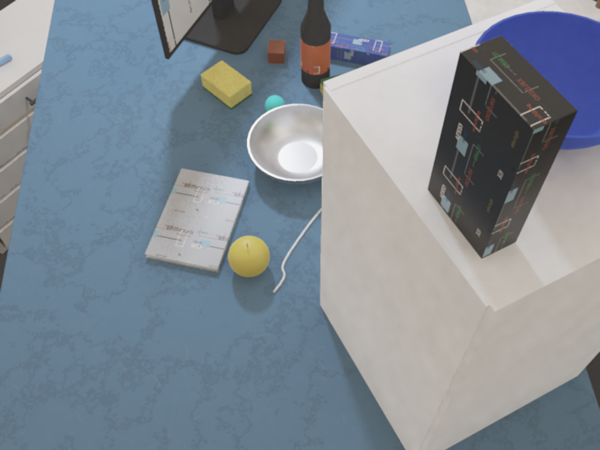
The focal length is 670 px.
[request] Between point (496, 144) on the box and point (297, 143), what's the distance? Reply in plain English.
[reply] The distance from point (496, 144) on the box to point (297, 143) is 84.4 cm.
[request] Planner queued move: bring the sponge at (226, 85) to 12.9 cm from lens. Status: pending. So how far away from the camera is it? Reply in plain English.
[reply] The range from the camera to the sponge at (226, 85) is 136.2 cm.
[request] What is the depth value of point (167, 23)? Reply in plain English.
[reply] Point (167, 23) is at a depth of 128.1 cm.
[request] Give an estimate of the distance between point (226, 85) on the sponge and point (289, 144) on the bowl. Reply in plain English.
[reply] Going straight from point (226, 85) on the sponge to point (289, 144) on the bowl covers 18.2 cm.
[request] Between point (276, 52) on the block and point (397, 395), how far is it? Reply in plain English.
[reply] The direct distance between point (276, 52) on the block and point (397, 395) works out to 80.4 cm.
